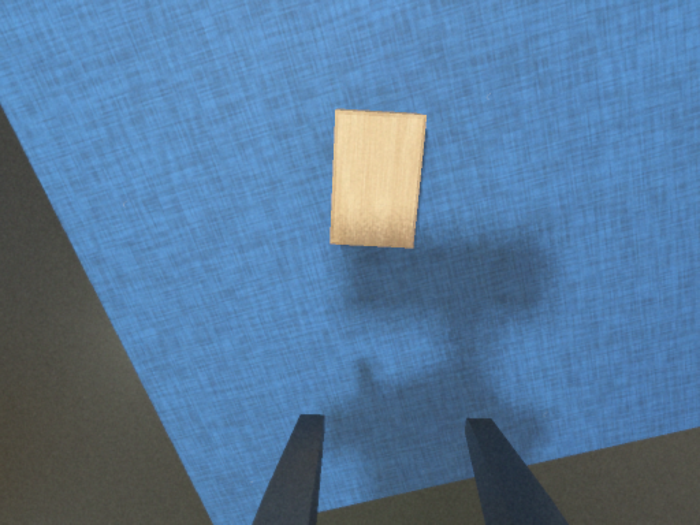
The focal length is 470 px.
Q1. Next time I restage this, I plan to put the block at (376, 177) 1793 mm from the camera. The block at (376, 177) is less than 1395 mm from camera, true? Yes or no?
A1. Yes

